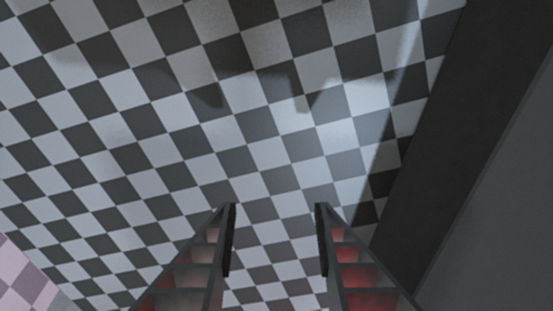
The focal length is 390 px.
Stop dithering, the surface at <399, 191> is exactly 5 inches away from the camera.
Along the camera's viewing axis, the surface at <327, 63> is 4 inches out.
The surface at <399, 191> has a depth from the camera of 5 inches.
